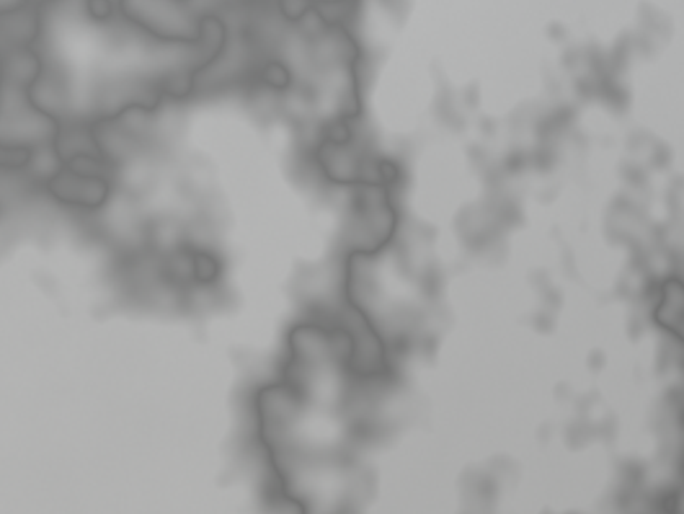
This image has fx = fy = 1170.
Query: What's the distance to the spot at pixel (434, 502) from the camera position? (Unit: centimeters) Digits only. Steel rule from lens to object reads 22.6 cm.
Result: 22.6
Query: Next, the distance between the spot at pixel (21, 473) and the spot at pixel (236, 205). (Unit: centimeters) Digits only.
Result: 6.1
